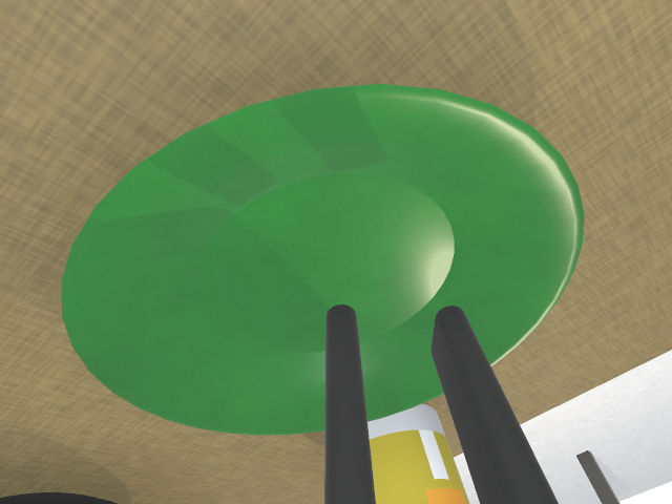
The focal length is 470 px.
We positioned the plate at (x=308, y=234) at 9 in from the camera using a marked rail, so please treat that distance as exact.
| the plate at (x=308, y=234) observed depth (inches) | 9 |
